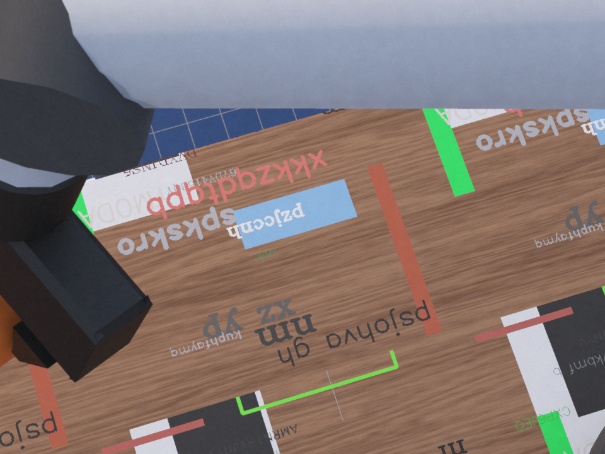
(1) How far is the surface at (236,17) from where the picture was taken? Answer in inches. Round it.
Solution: ~23 in.
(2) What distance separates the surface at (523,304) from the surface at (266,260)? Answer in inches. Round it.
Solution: ~5 in.
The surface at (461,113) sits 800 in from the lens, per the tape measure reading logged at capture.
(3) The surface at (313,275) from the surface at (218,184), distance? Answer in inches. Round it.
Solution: ~3 in.
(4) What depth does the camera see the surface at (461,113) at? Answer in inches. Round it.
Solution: 800 in can't be right. It looks like about 42 in.
